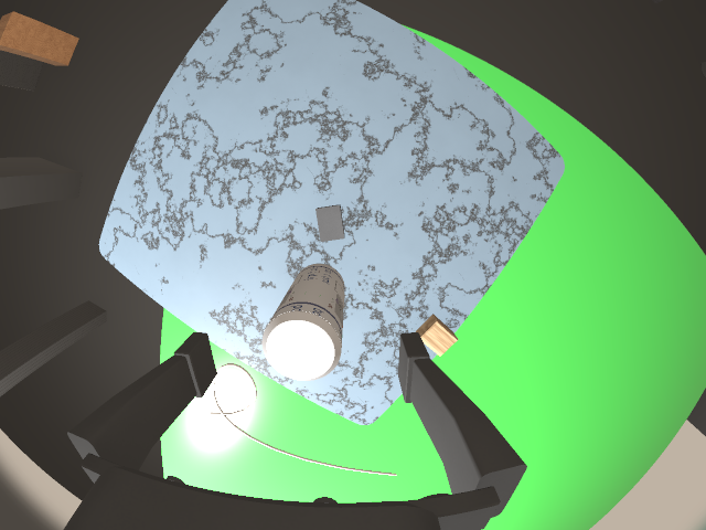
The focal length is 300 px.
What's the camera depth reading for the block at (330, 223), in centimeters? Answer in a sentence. The block at (330, 223) sits about 28.6 cm away.
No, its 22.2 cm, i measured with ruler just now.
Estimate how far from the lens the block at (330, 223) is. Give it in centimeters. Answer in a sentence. The camera is 22.2 cm from the block at (330, 223).
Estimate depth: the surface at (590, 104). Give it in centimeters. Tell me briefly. Depth: 80.8 cm.
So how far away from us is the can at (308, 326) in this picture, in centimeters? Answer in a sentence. The camera is 14.3 cm from the can at (308, 326).
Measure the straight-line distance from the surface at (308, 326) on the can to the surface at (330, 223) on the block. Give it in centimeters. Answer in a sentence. It comes to 9.9 cm.
